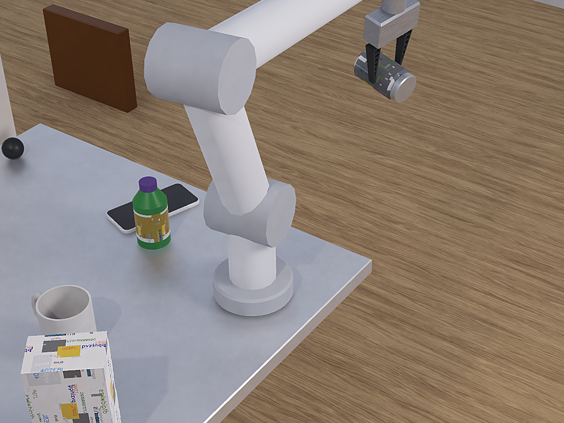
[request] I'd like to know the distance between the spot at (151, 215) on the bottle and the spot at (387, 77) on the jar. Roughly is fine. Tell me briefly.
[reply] roughly 0.5 metres
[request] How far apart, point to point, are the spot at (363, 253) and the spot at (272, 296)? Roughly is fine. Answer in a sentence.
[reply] I get 1.6 metres.
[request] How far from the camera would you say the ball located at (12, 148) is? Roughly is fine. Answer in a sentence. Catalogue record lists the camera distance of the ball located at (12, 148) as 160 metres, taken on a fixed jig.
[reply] I think there's been a mix-up: it looks like 1.9 metres, not 160 metres.
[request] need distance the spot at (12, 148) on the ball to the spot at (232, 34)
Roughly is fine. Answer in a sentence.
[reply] I'd say 0.8 metres.
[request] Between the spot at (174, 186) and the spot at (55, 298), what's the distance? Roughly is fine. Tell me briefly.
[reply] About 0.4 metres apart.
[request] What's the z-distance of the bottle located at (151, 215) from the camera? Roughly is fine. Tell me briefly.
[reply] Looks like 1.6 metres.
